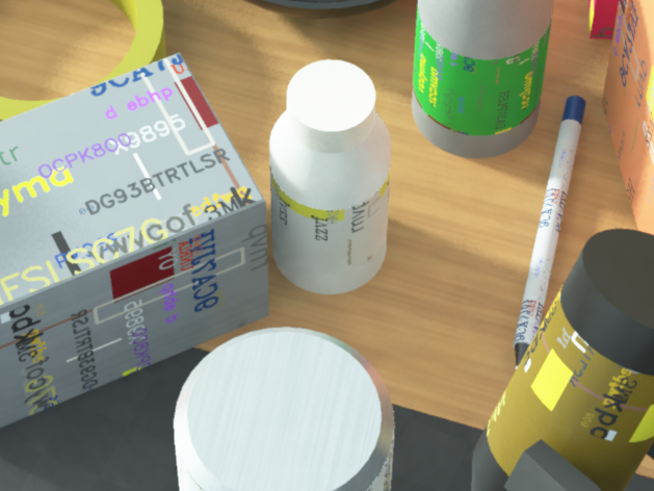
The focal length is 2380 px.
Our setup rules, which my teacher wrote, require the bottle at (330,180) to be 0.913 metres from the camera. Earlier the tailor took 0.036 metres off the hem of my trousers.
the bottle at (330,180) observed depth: 0.816 metres
